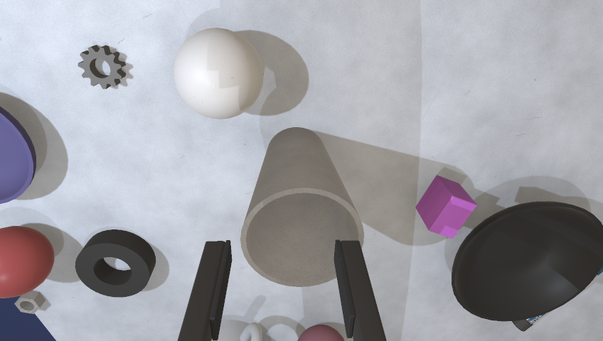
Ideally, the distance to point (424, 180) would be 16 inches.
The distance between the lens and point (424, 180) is 12.6 inches.
